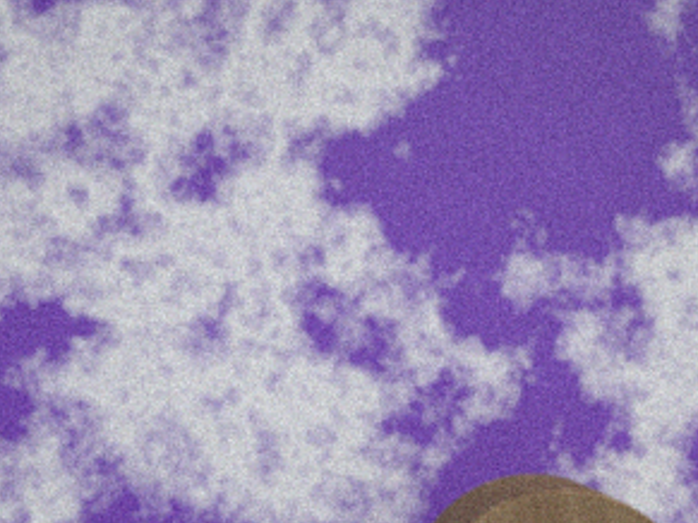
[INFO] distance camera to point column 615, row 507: 12.2 centimeters.
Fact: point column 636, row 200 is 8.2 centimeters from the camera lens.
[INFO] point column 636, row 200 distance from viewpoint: 8.2 centimeters.
